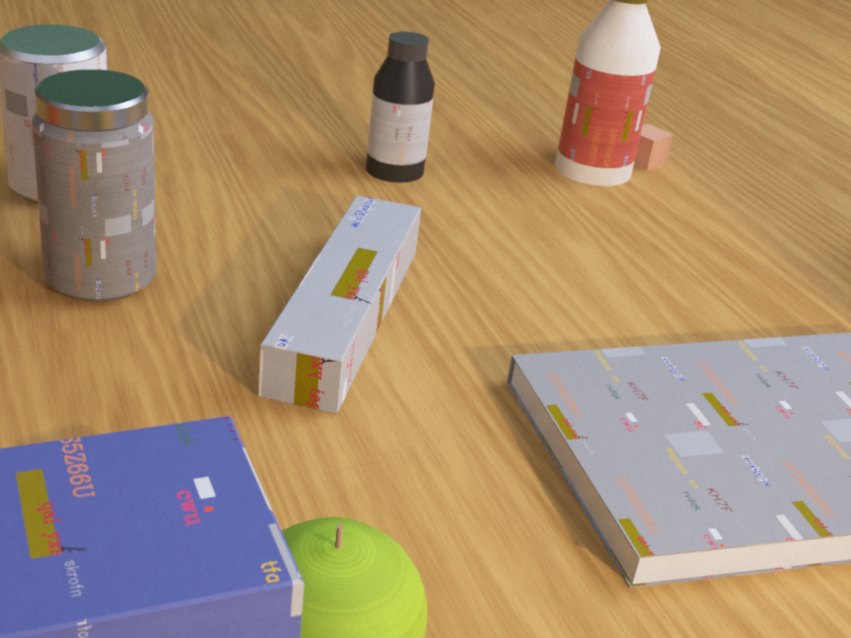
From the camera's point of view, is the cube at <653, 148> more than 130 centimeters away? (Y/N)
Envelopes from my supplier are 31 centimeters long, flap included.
N
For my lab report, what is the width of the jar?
~7 centimeters
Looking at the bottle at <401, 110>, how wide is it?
~5 centimeters
